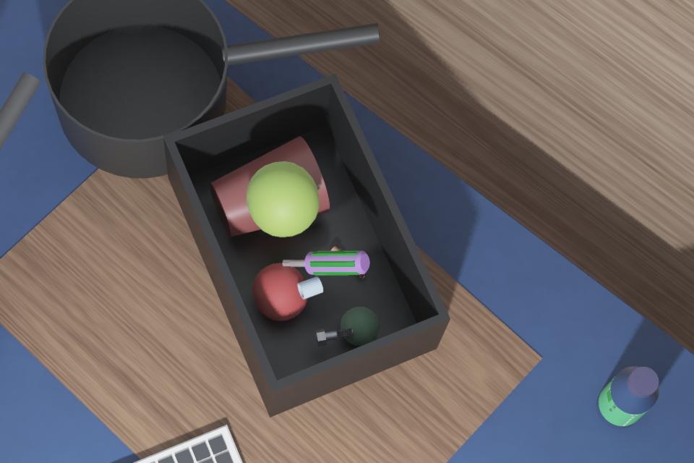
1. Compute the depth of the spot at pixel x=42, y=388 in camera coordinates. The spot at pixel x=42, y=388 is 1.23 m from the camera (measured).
1.23 m.
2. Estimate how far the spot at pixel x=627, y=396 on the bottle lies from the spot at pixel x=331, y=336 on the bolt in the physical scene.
About 0.23 m.
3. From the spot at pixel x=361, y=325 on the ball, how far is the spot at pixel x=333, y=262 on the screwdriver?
About 0.06 m.
